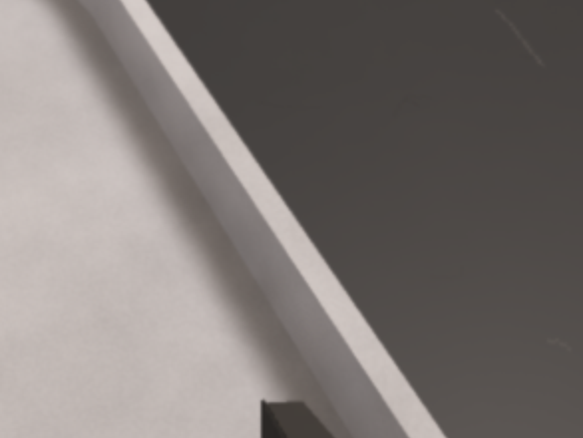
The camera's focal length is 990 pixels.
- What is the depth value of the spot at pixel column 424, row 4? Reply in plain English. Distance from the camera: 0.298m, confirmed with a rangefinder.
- It's 0.298m, as stated.
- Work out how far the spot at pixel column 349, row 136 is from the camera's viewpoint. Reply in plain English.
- That's 0.259m.
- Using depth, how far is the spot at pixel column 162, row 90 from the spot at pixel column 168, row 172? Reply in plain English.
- It comes to 0.02m.
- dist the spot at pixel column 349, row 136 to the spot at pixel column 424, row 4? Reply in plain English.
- 0.062m
